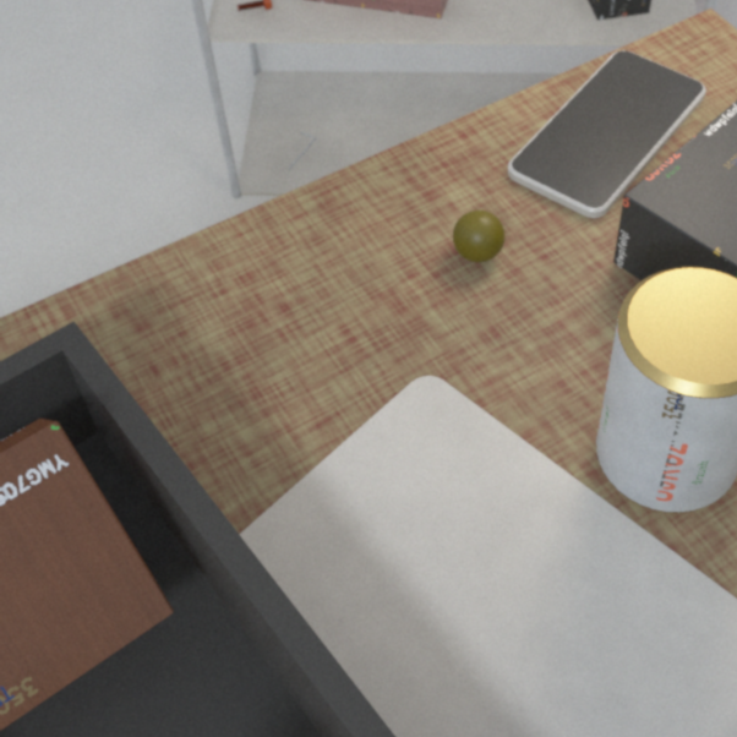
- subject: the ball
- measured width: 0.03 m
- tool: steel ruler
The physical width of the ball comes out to 0.03 m.
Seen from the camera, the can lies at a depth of 0.51 m.
